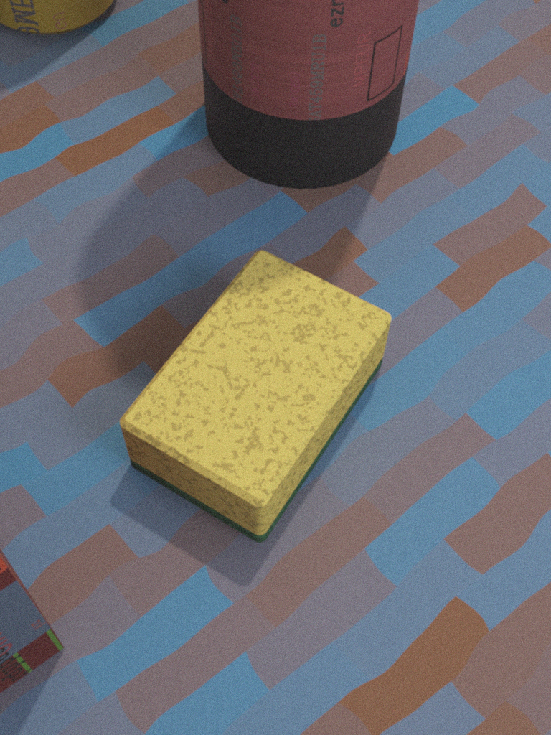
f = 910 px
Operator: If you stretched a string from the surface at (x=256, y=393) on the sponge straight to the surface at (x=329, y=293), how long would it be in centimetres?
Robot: 4.9 cm.
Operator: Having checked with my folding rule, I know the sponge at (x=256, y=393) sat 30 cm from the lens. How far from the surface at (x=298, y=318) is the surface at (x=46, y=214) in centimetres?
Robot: 13.2 cm.
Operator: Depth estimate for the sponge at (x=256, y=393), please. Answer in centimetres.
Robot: 30 cm.
